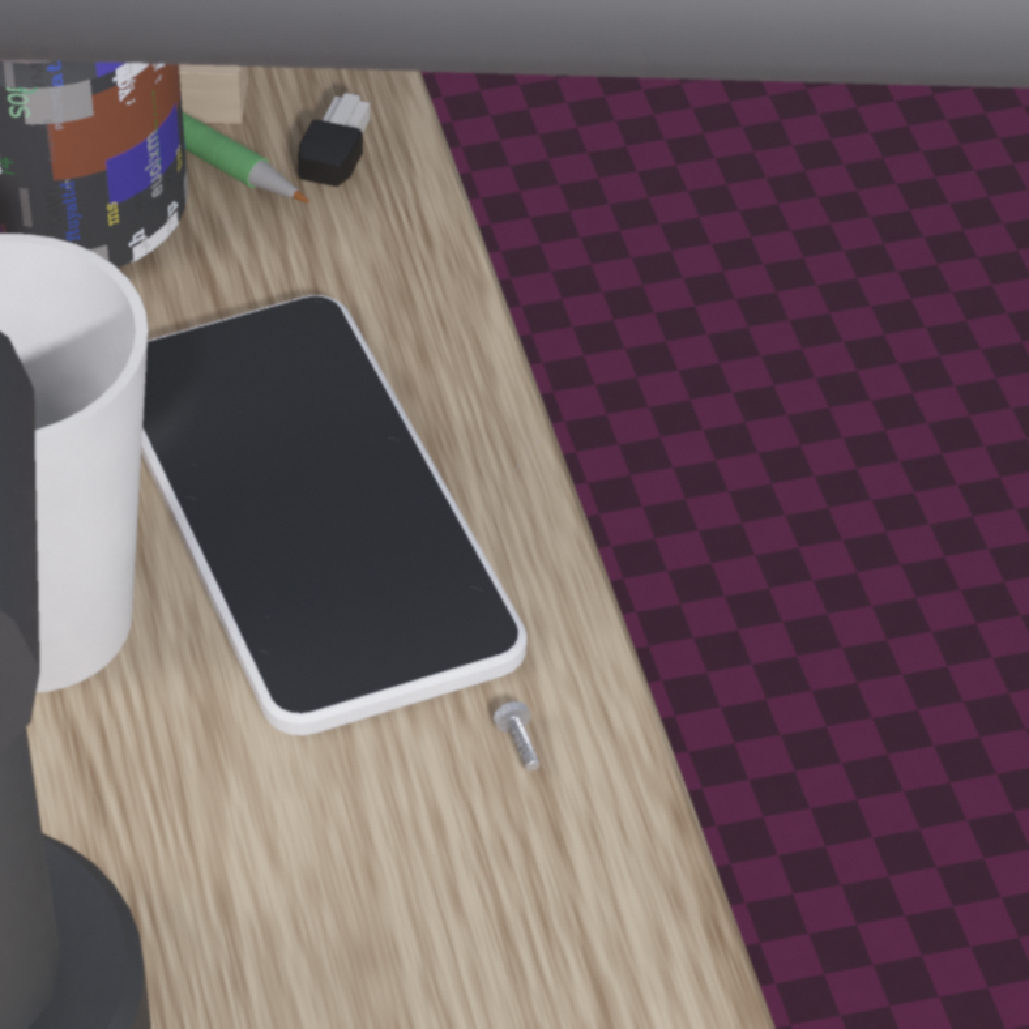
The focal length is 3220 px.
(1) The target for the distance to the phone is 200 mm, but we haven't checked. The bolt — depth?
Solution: 862 mm.
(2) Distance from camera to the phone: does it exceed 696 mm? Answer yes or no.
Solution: Yes.
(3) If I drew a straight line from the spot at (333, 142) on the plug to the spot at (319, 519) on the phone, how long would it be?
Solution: 159 mm.
